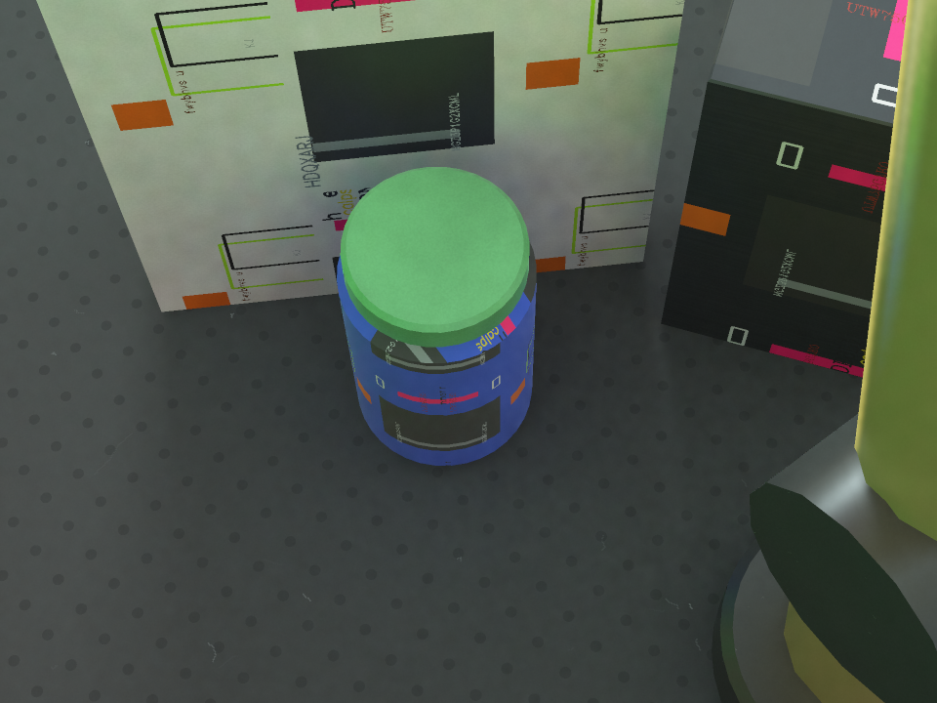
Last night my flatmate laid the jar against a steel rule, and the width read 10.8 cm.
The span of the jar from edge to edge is 10.8 cm.
